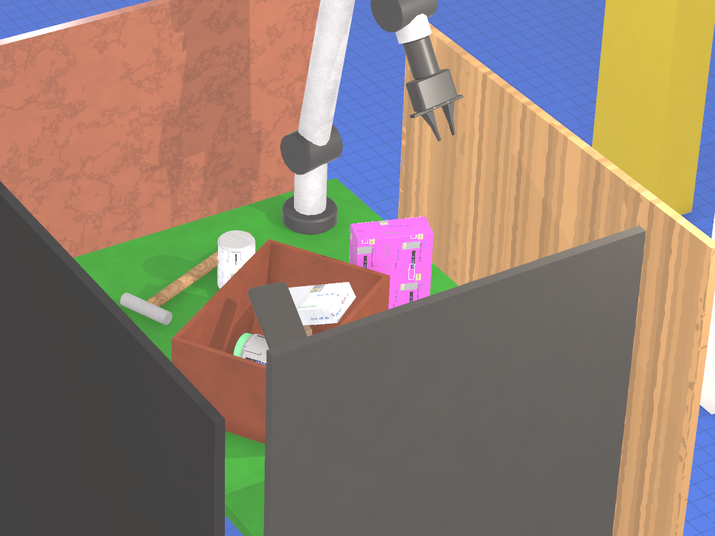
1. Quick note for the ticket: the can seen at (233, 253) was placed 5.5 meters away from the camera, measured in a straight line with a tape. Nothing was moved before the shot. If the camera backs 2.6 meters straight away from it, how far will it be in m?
That comes to 8.1 meters.
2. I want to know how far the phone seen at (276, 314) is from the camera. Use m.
The depth is 5.23 meters.
